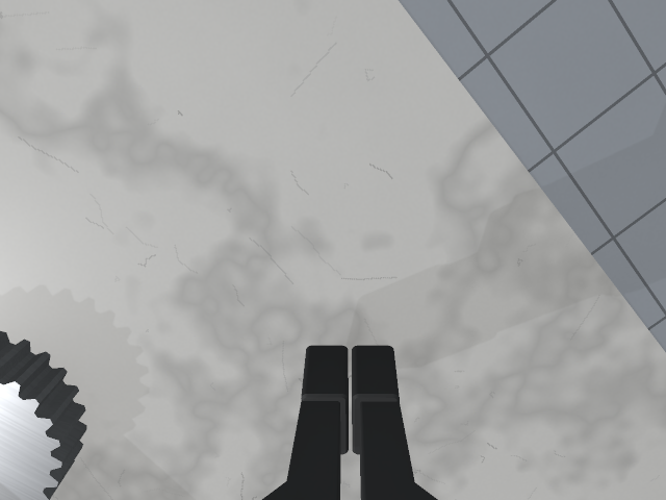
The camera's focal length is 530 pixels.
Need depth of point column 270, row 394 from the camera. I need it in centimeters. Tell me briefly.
Roughly 13 centimetres.
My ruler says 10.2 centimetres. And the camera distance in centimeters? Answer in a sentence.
The camera is 10.2 centimetres from point column 270, row 394.
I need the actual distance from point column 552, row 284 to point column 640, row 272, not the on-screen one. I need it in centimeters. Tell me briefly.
1.7 centimetres
